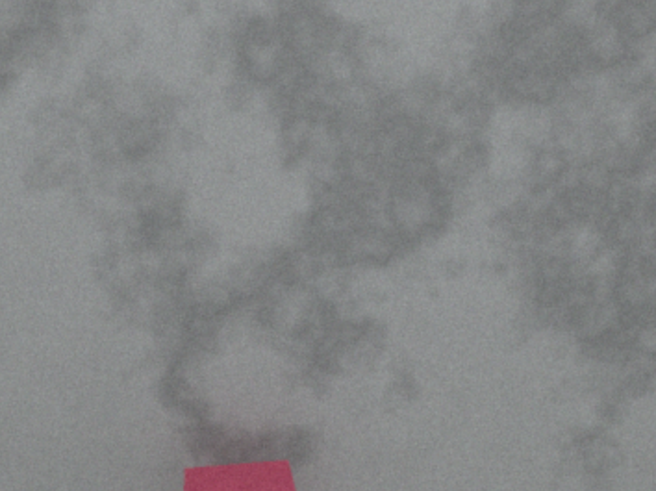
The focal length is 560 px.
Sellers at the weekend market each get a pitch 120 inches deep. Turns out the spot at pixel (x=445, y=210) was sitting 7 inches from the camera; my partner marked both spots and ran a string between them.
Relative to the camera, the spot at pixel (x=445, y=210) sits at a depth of 7 inches.
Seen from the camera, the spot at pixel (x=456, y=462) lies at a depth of 7.9 inches.
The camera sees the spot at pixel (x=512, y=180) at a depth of 7.1 inches.
